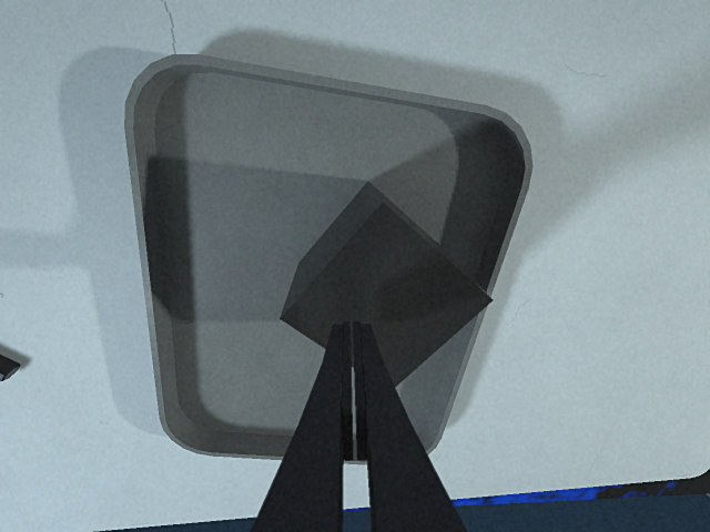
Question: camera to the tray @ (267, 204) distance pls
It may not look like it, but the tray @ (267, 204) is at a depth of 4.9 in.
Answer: 4.9 in

